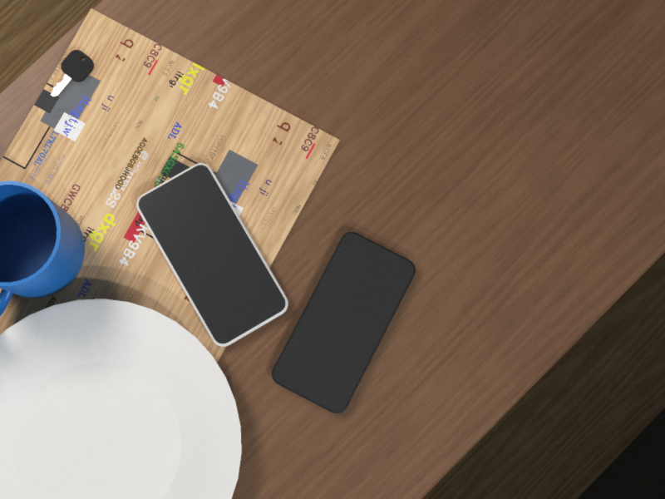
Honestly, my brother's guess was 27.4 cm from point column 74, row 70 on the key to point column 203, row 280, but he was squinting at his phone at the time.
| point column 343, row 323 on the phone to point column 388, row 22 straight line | 27.5 cm |
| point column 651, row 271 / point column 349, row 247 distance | 88.5 cm |
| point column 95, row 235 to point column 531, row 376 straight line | 40 cm |
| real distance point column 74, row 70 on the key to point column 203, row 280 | 22.3 cm |
